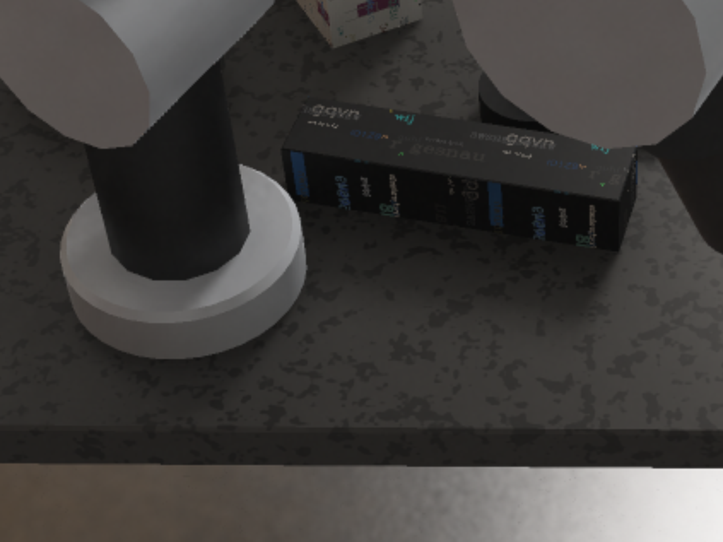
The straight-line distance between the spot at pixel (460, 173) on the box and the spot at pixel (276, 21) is 22.7cm.
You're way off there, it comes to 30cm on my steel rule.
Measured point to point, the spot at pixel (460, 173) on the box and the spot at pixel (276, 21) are 30cm apart.
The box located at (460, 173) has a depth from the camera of 143.6cm.
